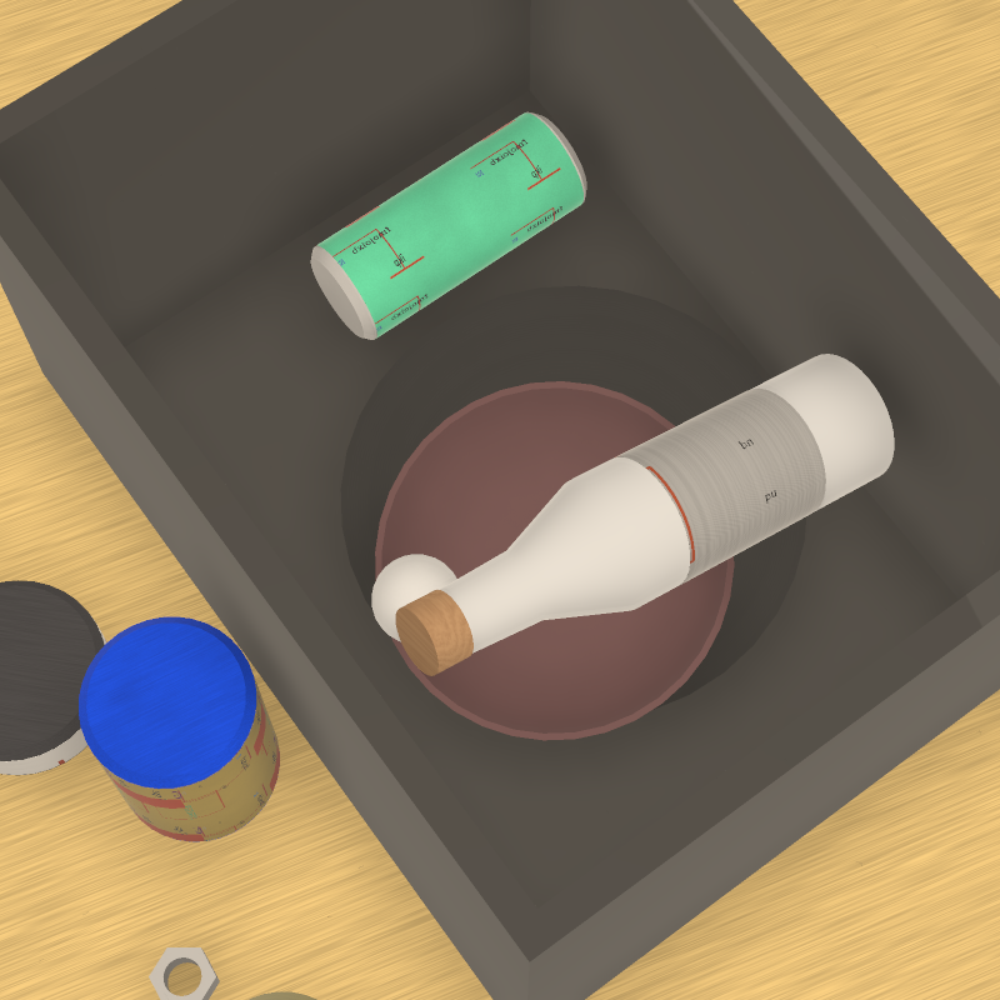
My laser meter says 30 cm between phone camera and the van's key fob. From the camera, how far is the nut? 98.7 cm
